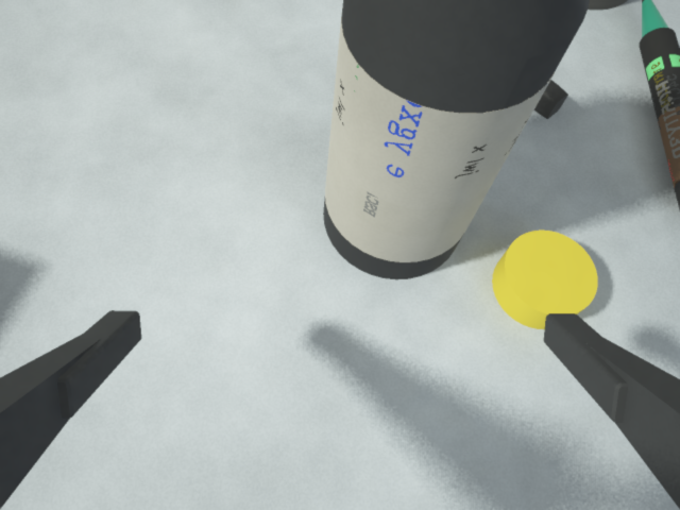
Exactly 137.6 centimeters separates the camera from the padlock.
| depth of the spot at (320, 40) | 26.3 centimeters |
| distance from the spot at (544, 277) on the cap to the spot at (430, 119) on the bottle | 9.4 centimeters |
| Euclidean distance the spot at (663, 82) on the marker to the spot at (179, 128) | 21 centimeters |
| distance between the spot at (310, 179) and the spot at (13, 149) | 11.8 centimeters |
